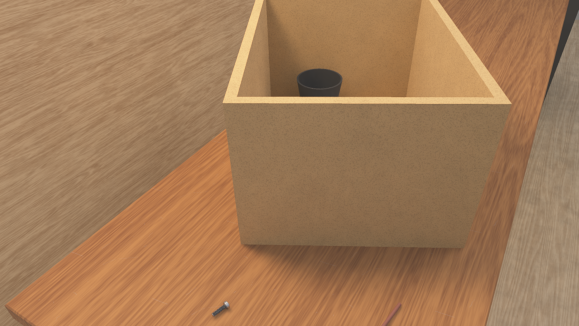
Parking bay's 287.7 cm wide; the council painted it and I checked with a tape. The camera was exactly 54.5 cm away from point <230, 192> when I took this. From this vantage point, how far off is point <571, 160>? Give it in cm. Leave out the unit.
173.7

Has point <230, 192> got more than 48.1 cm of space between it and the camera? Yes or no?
Yes

